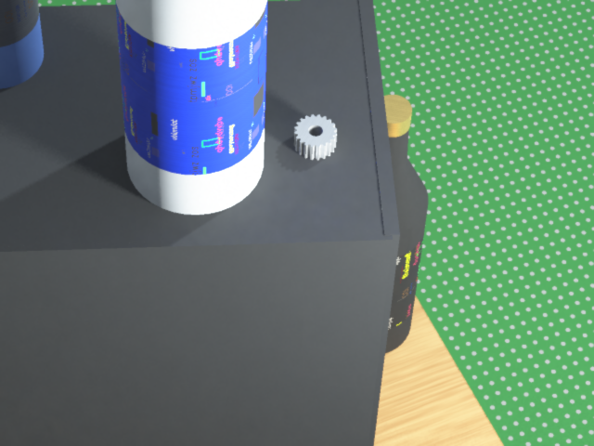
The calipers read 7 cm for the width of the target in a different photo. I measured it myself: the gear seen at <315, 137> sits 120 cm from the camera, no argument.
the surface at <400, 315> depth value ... 166 cm
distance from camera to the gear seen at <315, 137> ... 120 cm
